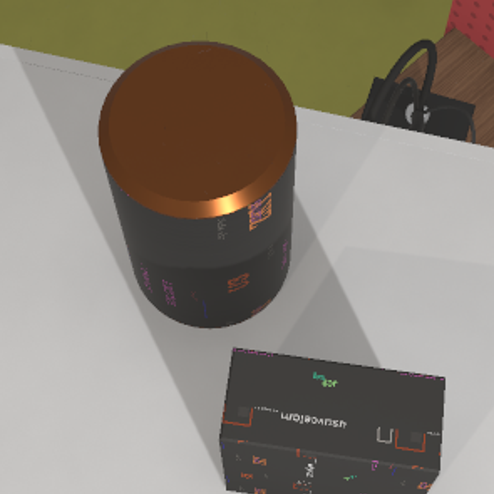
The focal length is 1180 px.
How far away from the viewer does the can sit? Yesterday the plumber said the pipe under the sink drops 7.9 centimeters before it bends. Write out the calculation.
Real size ≈ 6.2 cm
Opposite edges: (109, 184), (293, 184)
Apparent size = 293 - 109 = 184 px
Depth = focal length × real size / apparent size = 1180 × 6.2 / 184 = 39.8 cm
